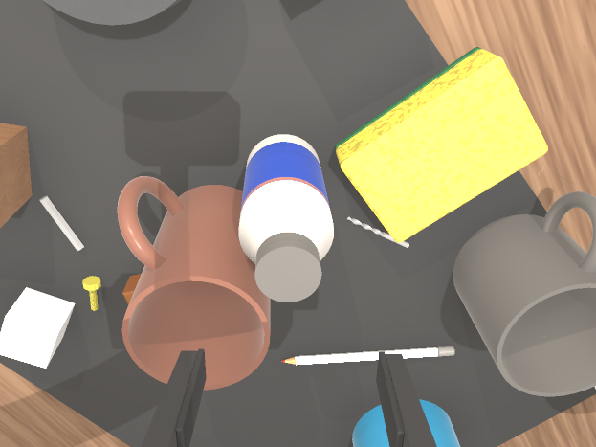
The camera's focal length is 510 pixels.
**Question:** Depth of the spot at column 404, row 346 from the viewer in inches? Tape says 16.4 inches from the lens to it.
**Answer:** 16.4 inches

